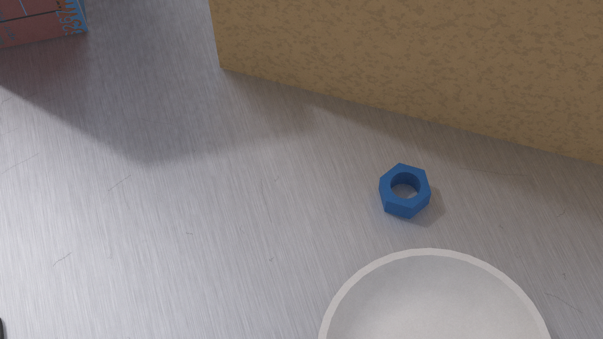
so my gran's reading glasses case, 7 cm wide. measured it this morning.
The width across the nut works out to 2.1 cm.
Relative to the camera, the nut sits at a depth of 35.6 cm.
